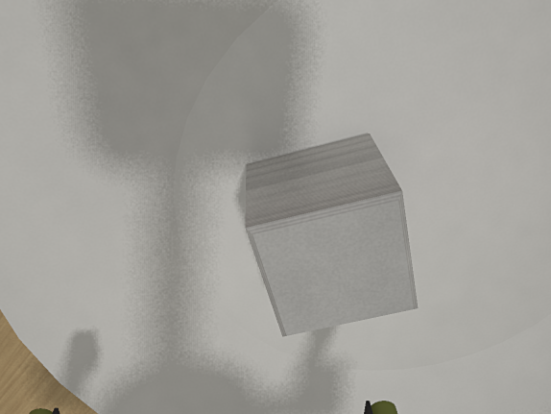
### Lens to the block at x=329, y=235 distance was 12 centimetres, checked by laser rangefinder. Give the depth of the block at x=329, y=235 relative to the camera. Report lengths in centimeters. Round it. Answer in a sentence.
The z-distance from the camera to the block at x=329, y=235 is 12 centimetres.

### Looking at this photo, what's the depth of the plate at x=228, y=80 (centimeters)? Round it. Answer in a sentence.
The depth of the plate at x=228, y=80 is 14 centimetres.

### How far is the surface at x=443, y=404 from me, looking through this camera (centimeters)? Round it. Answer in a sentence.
Seen from the camera, the surface at x=443, y=404 lies at a depth of 21 centimetres.

